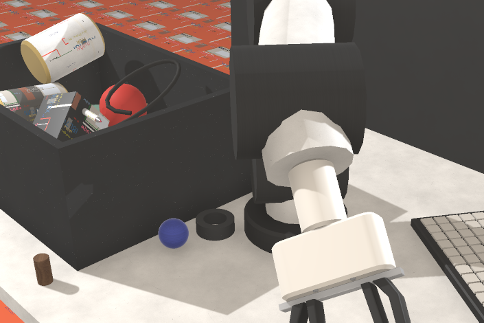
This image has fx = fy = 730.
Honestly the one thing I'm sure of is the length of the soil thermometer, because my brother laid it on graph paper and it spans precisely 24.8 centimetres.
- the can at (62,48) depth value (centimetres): 111.1
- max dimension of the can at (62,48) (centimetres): 12.4
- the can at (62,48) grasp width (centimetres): 7.3
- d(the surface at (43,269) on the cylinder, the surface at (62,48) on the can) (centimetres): 39.4
